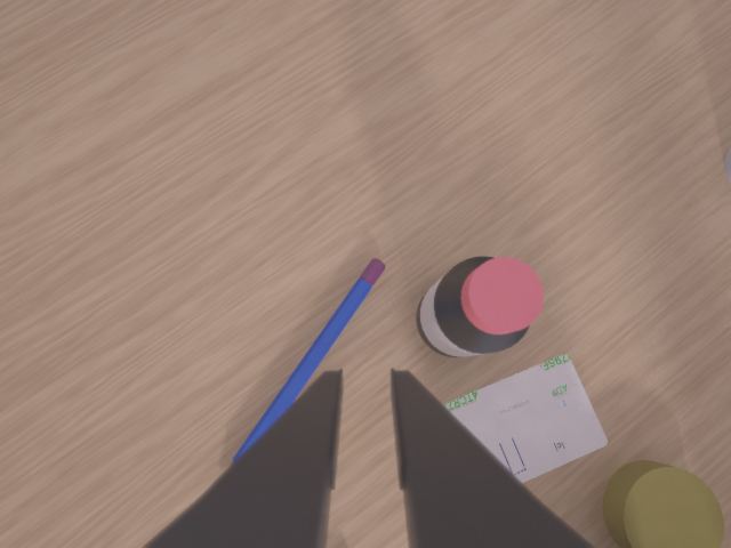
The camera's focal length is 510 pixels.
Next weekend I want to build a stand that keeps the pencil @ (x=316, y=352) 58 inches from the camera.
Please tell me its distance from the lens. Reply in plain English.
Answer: The pencil @ (x=316, y=352) sits 10.9 inches from the camera.
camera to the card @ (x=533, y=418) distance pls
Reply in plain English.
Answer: The distance from the camera to the card @ (x=533, y=418) is 11.1 inches.
